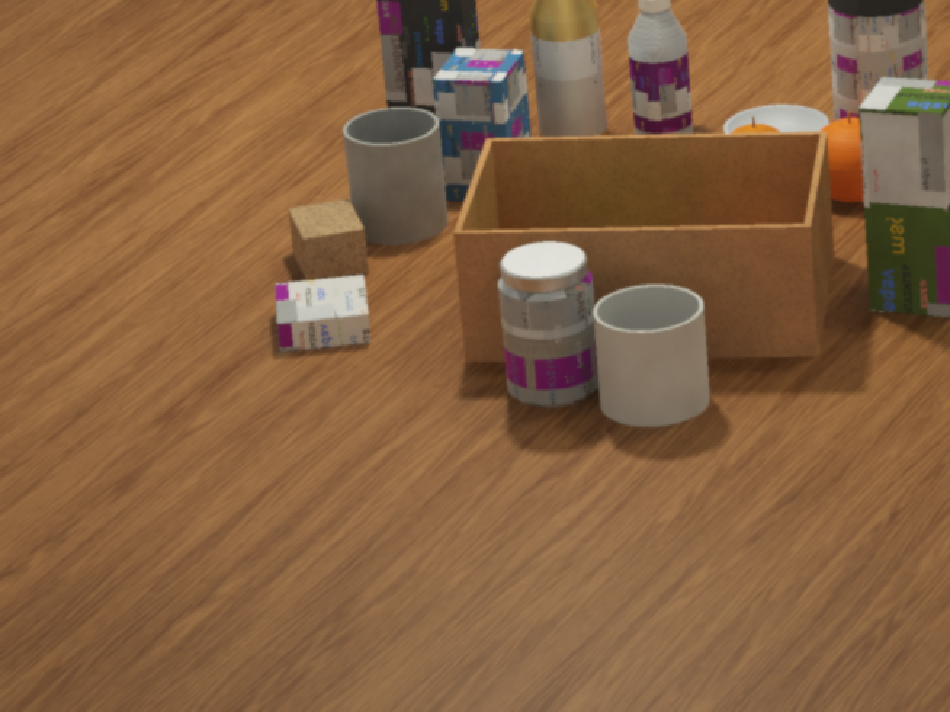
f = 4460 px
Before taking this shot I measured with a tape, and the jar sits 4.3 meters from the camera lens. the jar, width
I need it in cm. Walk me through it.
Depth = 430.0 cm (given)
Edge pixels: (503, 329), (593, 320)
Apparent size = √((593 − 503)² + (329 − 320)²) = 90 px
True size = depth × apparent size ÷ focal length = 430.0 × 90 ÷ 4460 = 8.7 cm
